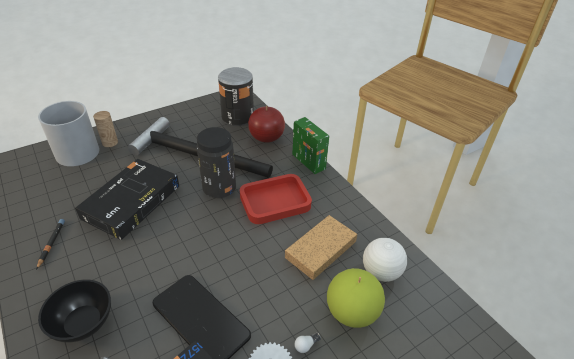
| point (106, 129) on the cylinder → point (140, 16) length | 2604 millimetres |
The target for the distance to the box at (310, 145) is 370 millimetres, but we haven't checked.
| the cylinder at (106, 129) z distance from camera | 887 millimetres |
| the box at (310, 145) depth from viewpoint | 838 millimetres |
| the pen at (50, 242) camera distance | 715 millimetres |
